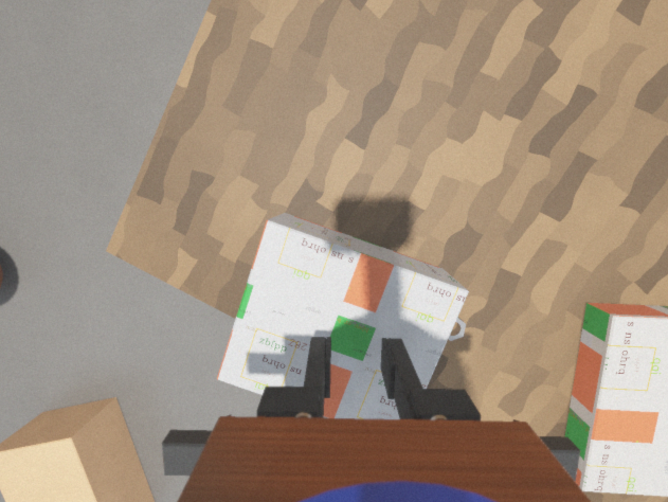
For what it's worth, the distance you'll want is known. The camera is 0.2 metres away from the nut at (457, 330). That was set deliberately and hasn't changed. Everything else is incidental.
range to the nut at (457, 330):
0.2 metres
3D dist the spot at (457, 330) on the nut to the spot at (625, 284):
0.09 metres
